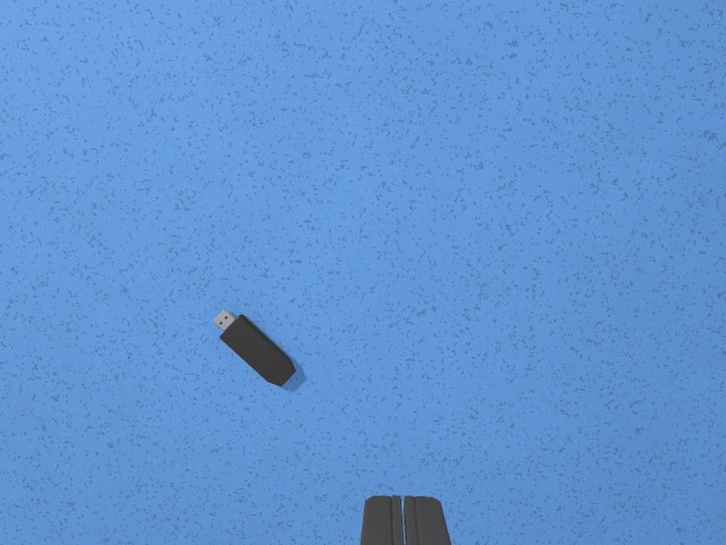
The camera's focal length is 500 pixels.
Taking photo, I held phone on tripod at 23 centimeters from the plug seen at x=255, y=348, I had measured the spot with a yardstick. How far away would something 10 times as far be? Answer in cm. 230
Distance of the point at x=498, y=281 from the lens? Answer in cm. 22.9
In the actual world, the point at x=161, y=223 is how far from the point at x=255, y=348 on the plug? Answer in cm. 7.1
